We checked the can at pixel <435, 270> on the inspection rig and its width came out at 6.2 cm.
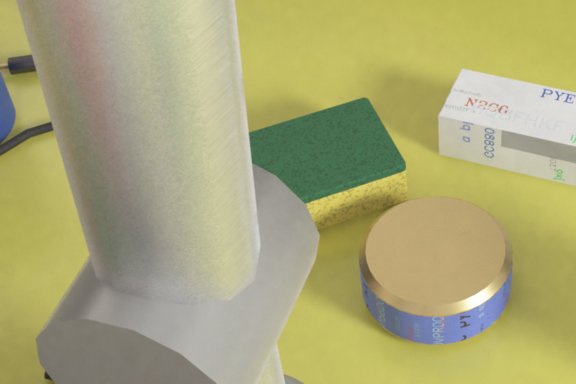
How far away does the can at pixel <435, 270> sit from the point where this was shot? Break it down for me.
True size = 6.2 cm (given)
Opposite edges: (359, 270), (511, 270)
Size in the image = 511 - 359 = 152 px
Focal length ~ 1100 px
Distance from the camera = focal length * true size / size in the image = 1100 * 6.2 / 152 = 44.9 cm
